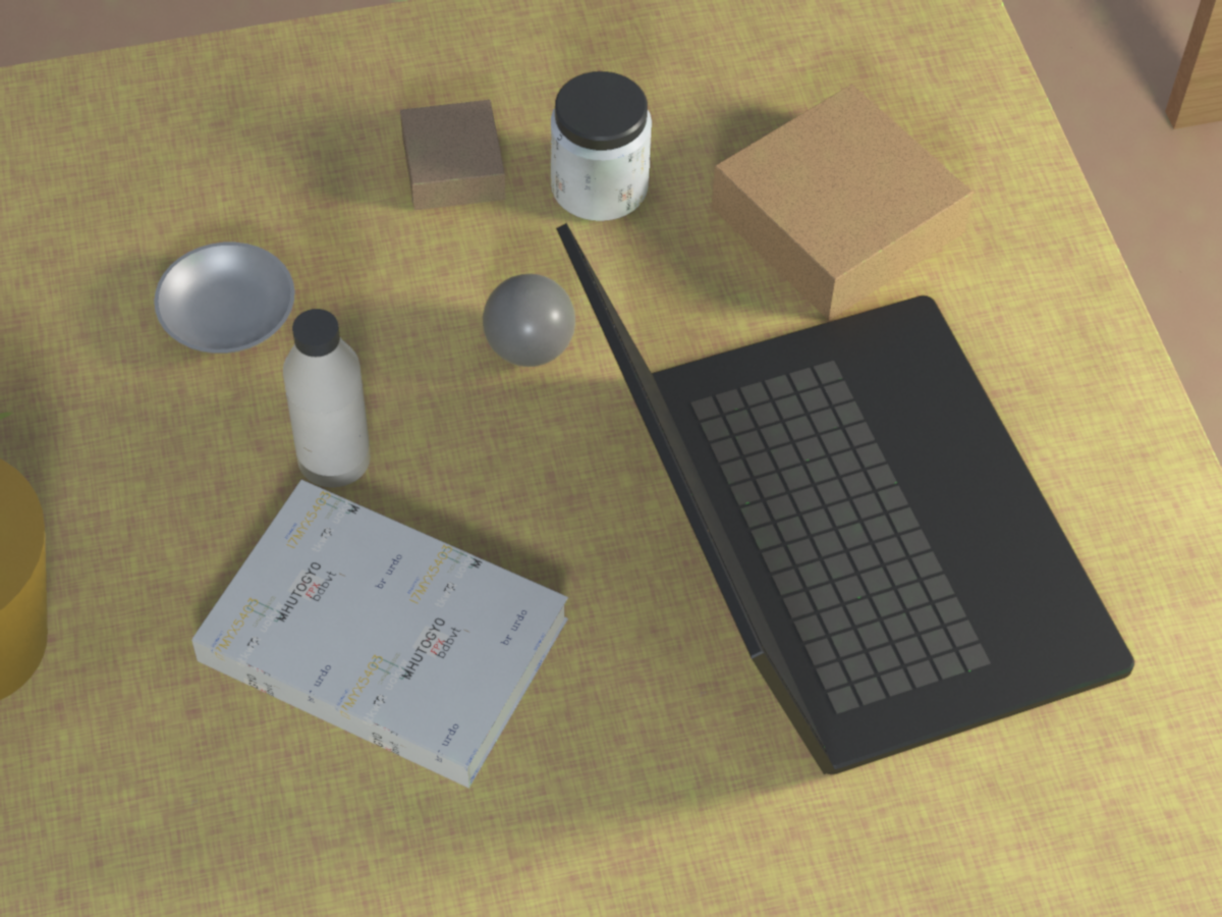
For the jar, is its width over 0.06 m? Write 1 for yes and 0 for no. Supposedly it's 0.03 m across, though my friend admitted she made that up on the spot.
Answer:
1
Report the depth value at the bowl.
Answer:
1.71 m
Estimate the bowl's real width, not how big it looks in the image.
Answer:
0.1 m
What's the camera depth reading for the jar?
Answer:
1.69 m
